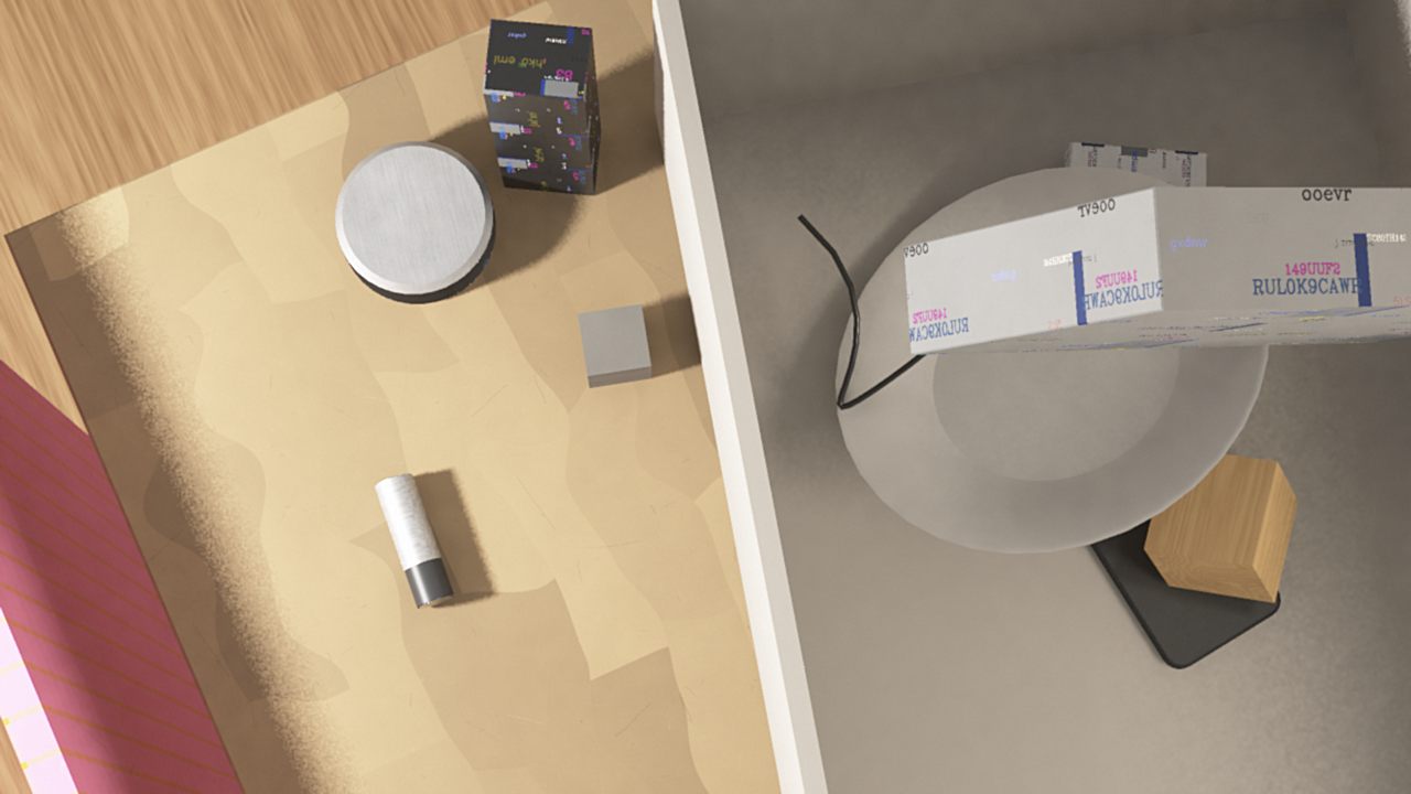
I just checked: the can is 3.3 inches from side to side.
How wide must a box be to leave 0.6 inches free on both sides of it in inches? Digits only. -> 4.5
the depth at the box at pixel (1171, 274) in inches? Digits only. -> 47.2
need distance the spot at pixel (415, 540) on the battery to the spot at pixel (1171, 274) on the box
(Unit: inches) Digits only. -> 19.8
